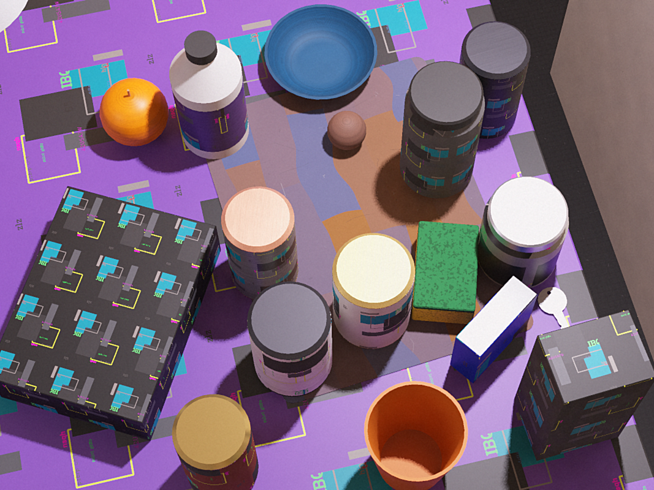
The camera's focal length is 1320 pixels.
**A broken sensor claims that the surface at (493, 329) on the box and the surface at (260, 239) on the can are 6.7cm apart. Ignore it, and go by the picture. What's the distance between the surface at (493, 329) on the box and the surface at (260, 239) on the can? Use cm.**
22.5

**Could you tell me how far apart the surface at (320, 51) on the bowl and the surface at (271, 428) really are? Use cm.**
41.4

